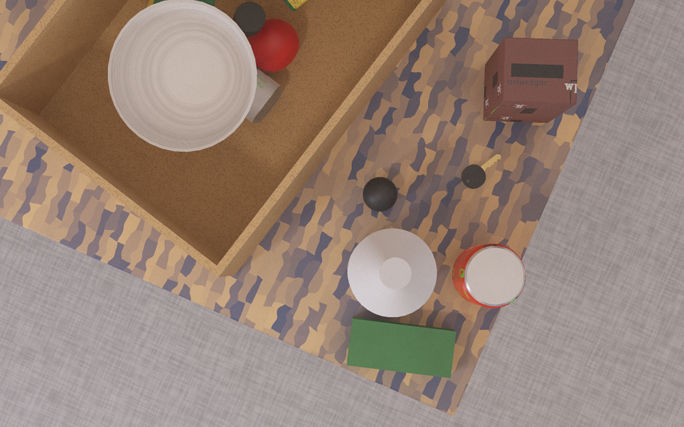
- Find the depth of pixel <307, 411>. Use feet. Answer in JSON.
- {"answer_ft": 7.6}
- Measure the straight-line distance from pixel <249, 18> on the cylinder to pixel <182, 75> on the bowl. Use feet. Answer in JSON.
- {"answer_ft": 0.4}
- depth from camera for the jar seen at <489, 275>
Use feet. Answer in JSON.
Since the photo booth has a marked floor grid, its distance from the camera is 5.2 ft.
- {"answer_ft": 5.2}
